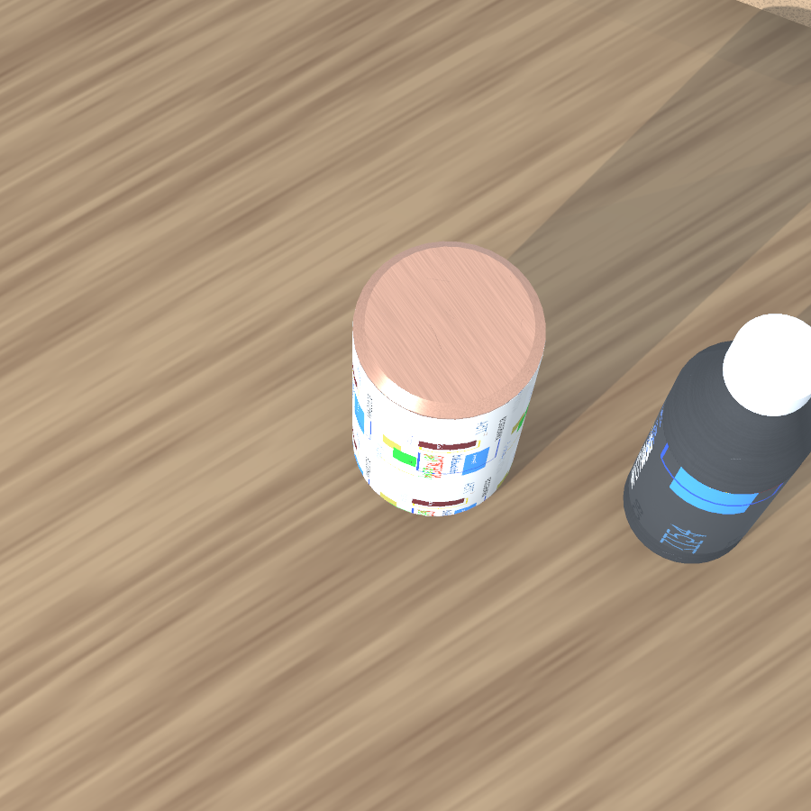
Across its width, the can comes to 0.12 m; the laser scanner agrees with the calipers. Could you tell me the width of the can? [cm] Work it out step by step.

Real size = 12.0 cm (as stated)
So the width is 12.0 cm.
